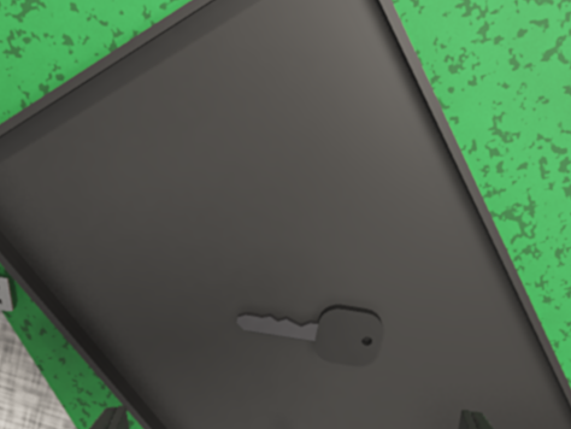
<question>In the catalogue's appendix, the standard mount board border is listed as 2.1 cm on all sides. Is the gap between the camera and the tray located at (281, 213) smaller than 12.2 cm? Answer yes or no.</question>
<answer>No</answer>
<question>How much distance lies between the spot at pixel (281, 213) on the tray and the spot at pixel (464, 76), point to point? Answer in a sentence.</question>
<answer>The spot at pixel (281, 213) on the tray and the spot at pixel (464, 76) are 7.3 cm apart.</answer>
